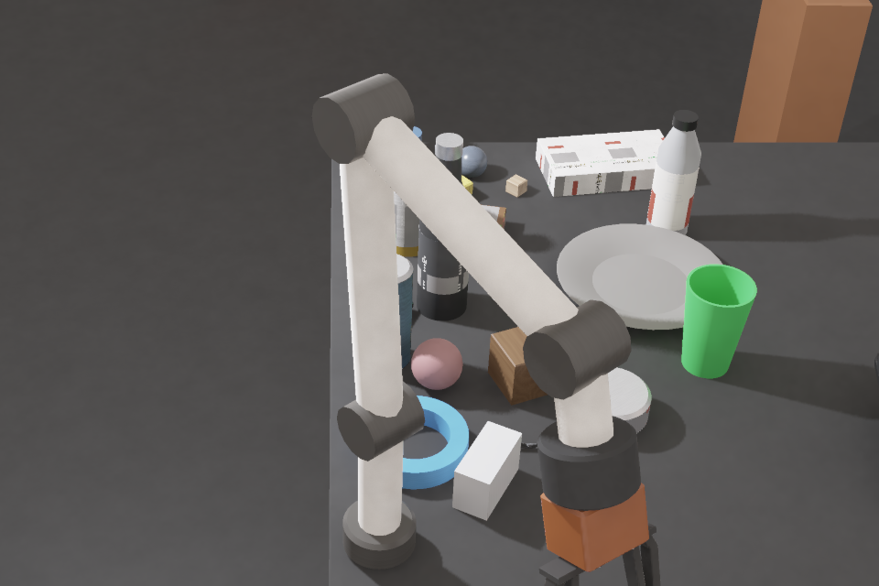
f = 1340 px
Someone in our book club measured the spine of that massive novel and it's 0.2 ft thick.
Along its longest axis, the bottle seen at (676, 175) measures 0.5 ft.
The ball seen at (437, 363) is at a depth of 4.8 ft.
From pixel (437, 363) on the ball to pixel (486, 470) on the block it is 0.6 ft.
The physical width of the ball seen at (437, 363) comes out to 0.2 ft.
